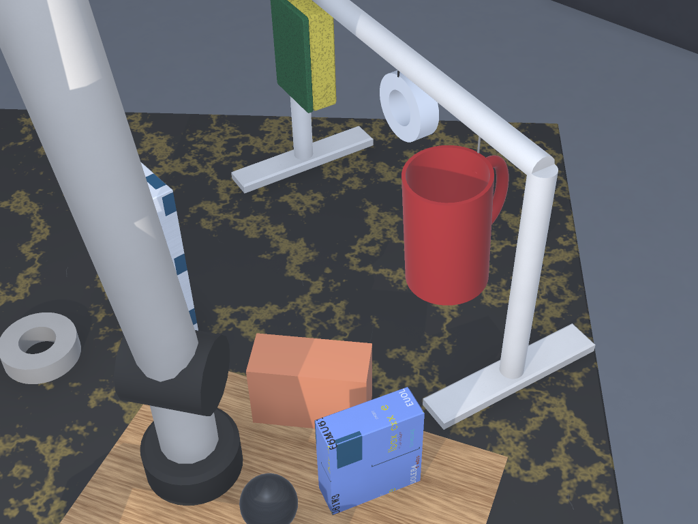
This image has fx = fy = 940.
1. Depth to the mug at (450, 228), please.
68.7 cm.
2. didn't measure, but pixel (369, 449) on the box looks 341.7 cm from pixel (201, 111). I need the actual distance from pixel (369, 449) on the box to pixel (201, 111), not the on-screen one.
210.4 cm.
